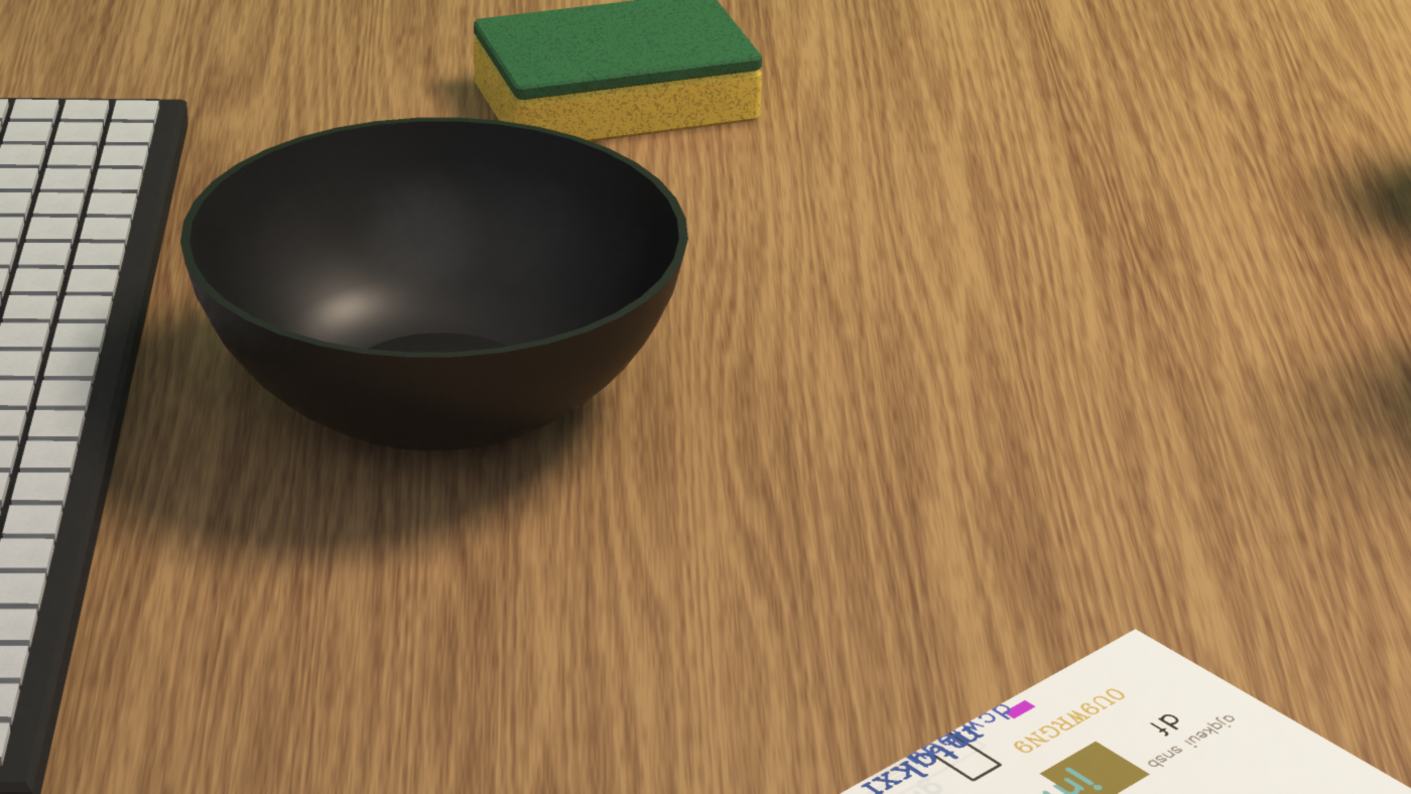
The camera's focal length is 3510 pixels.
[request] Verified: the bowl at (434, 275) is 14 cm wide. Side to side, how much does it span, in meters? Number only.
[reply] 0.14
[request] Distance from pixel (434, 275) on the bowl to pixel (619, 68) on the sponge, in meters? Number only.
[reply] 0.14
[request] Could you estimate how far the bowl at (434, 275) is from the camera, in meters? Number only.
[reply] 1.11
